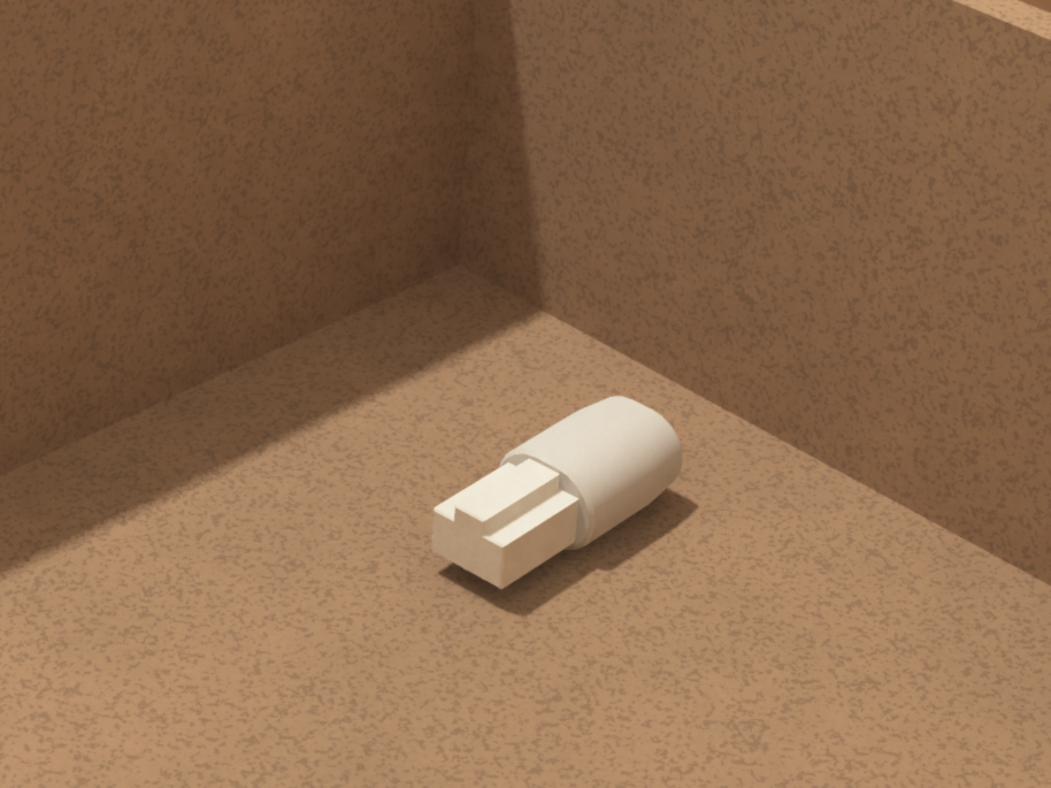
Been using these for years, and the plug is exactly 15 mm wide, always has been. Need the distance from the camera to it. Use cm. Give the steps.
Actual size ~ 1.5 cm (from the question)
Opposite edges: (523, 443), (585, 544)
Size in pixels = sqrt((585 - 523)**2 + (544 - 443)**2) = 119 px
Focal length ~ 3060 px
Distance = focal length * actual size / size in pixels = 3060 * 1.5 / 119 = 38.6 cm
